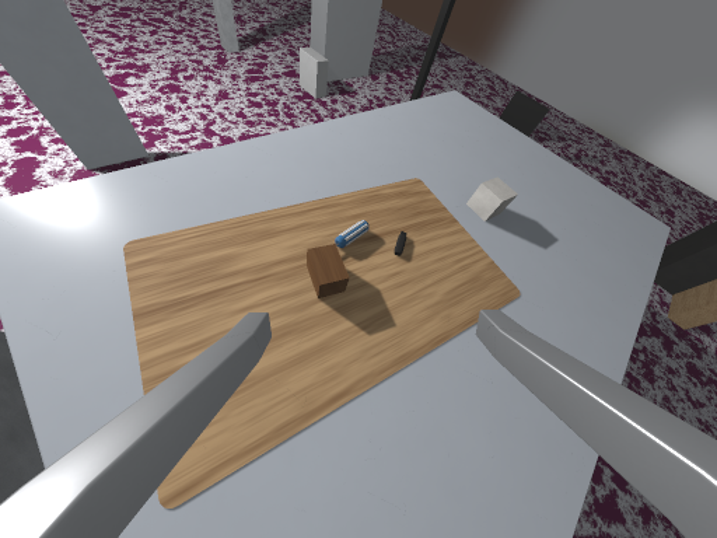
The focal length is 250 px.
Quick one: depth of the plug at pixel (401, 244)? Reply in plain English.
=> The depth is 0.406 metres.
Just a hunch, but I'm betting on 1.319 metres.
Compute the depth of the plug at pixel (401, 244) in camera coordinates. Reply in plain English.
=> Around 0.406 metres.
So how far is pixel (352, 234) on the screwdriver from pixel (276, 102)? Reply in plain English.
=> Just about 2.251 metres.
